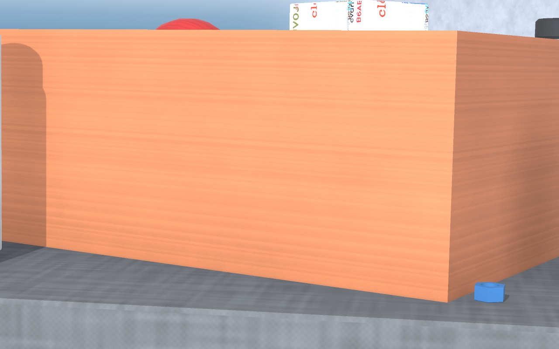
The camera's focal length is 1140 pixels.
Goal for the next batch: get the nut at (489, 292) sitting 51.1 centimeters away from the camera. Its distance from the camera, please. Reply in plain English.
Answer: The nut at (489, 292) sits about 50.5 centimeters away.
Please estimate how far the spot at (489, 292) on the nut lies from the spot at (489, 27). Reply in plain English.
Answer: Roughly 504.5 centimeters.
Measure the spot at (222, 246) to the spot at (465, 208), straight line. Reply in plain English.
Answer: ~12.6 centimeters
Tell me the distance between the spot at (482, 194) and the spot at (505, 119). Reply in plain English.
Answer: 4.3 centimeters or so.
